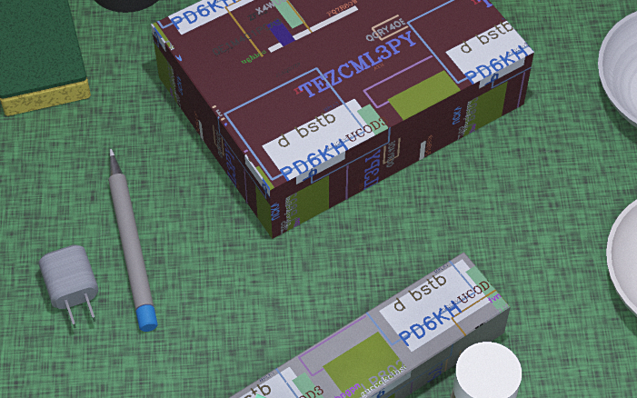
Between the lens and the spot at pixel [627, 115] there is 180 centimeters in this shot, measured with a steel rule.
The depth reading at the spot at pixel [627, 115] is 180 centimeters.
